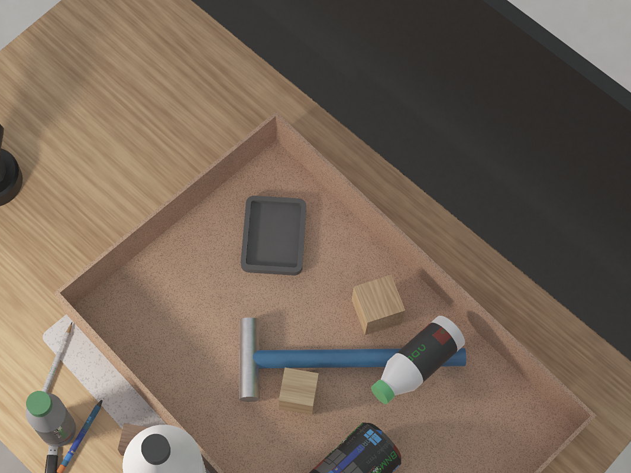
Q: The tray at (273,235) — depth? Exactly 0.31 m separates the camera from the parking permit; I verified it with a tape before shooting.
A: 1.67 m.
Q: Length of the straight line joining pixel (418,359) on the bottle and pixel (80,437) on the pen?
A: 0.46 m.
